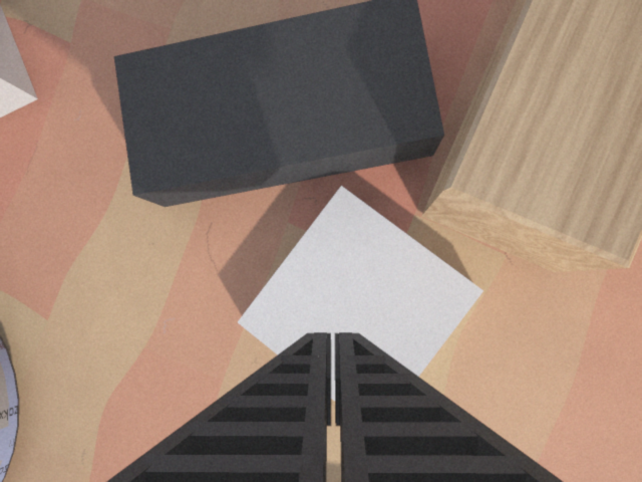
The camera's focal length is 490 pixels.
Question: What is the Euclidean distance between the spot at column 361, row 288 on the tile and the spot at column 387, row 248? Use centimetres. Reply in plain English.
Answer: My estimate is 1.3 centimetres.

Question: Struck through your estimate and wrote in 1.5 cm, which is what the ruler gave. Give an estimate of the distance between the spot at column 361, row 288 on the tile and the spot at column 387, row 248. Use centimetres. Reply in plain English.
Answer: Straight line: 1.5 centimetres.

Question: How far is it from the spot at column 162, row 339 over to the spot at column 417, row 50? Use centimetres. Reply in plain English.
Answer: 12.4 centimetres

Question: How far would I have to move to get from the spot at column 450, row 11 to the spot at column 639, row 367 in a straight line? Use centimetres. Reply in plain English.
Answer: I get 13 centimetres.

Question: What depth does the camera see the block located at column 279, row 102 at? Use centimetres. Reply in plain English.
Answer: The camera is 14.6 centimetres from the block located at column 279, row 102.

